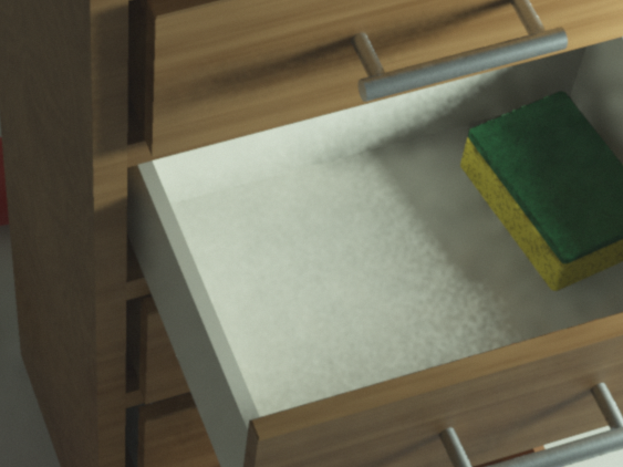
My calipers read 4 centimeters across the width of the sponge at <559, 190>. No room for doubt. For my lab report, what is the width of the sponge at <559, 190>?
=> The width across the sponge at <559, 190> works out to 4 centimeters.
